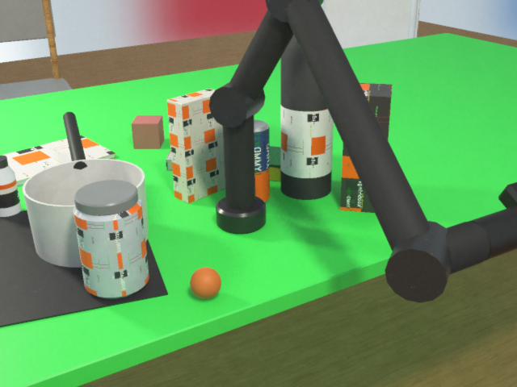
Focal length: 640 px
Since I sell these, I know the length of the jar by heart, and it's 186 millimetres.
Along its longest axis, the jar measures 186 millimetres.
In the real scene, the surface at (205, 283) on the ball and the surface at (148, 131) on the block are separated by 718 millimetres, point to point.
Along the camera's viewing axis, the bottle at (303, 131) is 1274 millimetres out.
